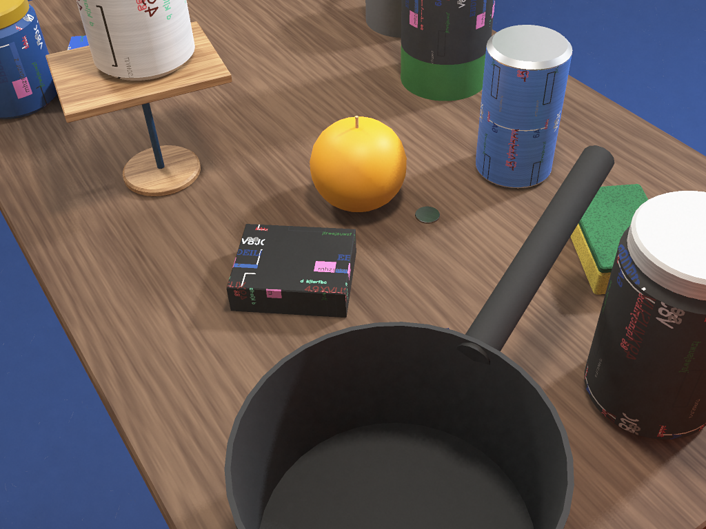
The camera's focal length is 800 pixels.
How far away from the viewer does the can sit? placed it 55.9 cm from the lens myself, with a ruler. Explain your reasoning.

Depth = 55.9 cm (your figure)
No estimate is needed, so the answer is 55.9 cm.
